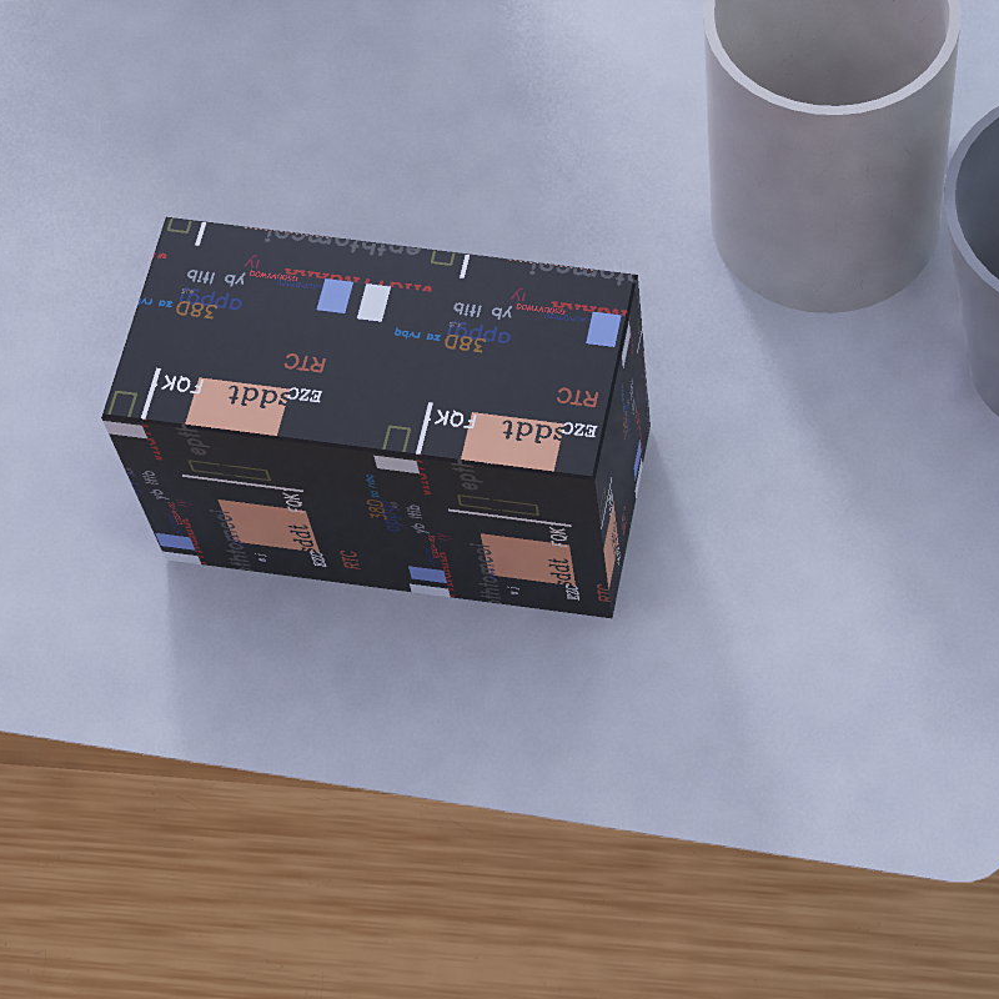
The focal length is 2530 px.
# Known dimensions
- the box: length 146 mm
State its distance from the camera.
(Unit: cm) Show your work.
Actual size = 14.6 cm (from the question)
Edge pixels: (114, 379), (645, 449)
Size in pixels = sqrt((645 - 114)^2 + (449 - 379)^2) = 536 px
Depth = focal length * actual size / size in pixels = 2530 * 14.6 / 536 = 68.9 cm
